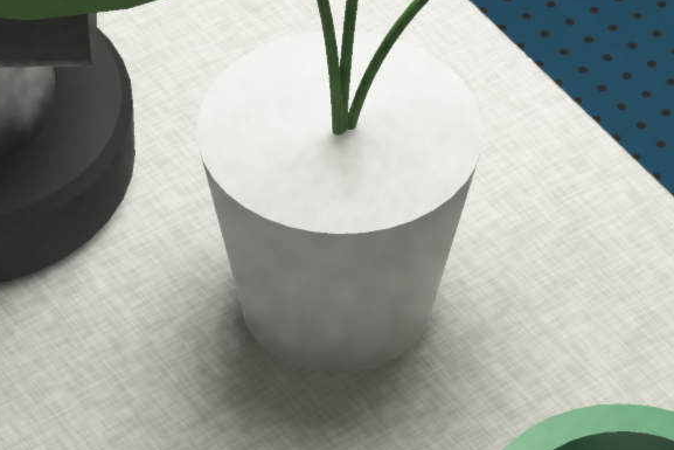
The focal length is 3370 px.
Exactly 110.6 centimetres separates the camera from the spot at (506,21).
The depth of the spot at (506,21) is 110.6 centimetres.
